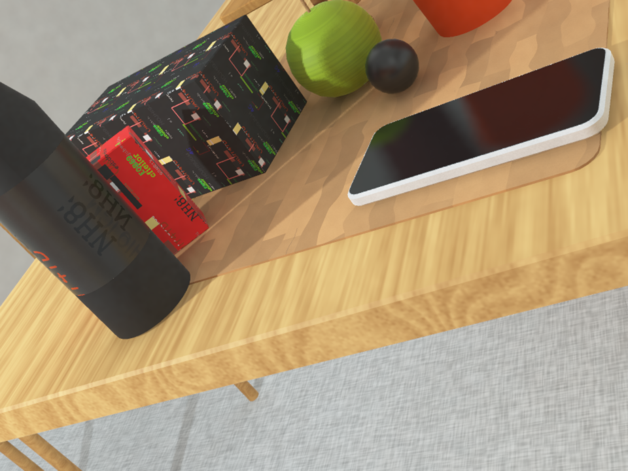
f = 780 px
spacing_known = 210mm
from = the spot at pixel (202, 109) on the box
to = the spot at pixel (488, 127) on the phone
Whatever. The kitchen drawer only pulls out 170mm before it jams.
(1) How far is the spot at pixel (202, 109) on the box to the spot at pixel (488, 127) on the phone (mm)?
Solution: 210mm
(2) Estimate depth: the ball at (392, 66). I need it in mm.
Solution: 493mm
